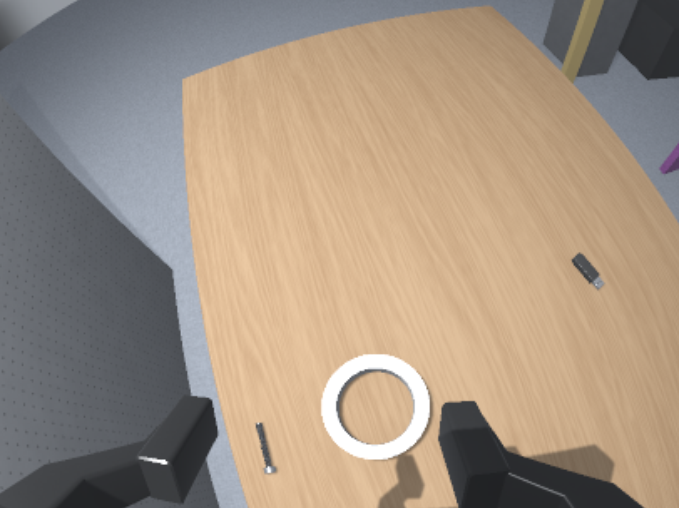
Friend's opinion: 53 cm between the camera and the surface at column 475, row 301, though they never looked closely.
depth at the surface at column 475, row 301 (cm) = 41
